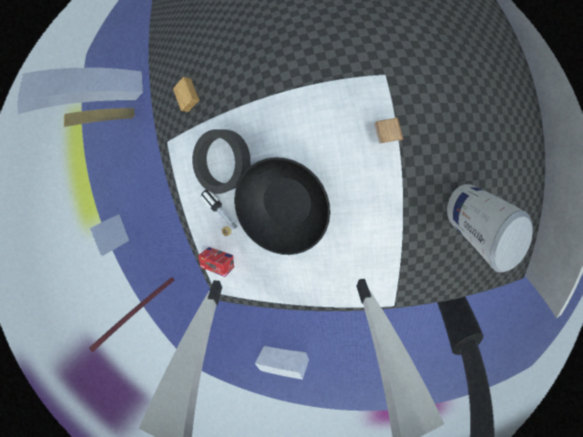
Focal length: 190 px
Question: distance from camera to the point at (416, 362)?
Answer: 137.4 centimetres

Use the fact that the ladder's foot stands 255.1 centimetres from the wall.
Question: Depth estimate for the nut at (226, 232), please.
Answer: 33.8 centimetres

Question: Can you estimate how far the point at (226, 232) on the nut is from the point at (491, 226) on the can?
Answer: 38.1 centimetres

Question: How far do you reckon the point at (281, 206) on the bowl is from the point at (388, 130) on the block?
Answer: 17.8 centimetres

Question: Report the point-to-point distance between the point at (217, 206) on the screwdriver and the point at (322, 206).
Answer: 17.2 centimetres

